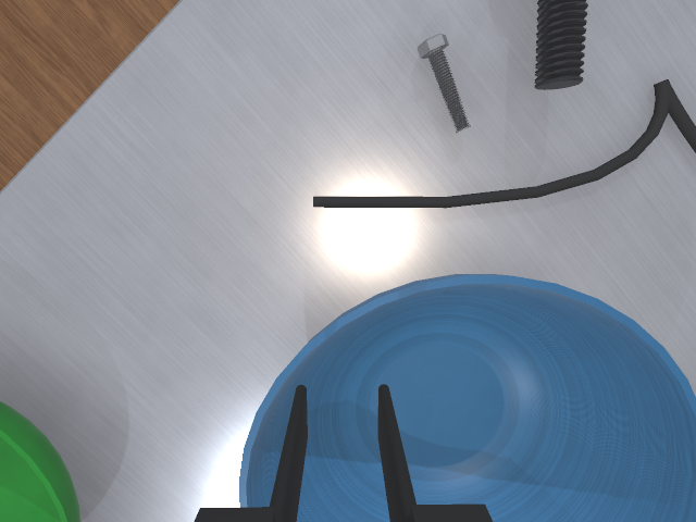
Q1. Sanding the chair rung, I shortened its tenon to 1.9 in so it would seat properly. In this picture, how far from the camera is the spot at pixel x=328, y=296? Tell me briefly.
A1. Somewhere near 8.7 in.

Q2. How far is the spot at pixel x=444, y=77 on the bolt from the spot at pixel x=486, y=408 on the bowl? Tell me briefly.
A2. Around 6.9 in.

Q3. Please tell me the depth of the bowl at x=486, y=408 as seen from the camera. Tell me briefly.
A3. Depth: 9 in.

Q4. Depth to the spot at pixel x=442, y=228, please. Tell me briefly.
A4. The depth is 8.4 in.

